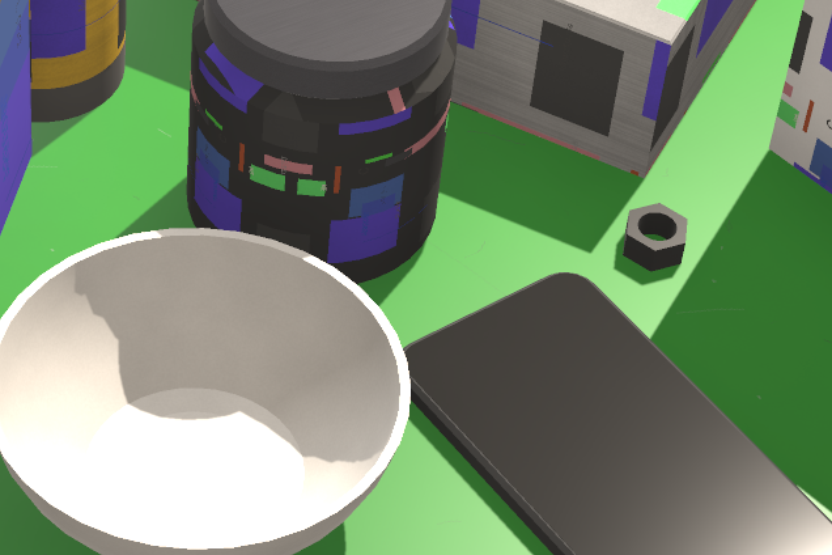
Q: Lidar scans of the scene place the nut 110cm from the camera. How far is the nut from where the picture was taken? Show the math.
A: Distance ~ 110.0 cm, as given
No estimate is needed, so the answer is 110.0 cm.
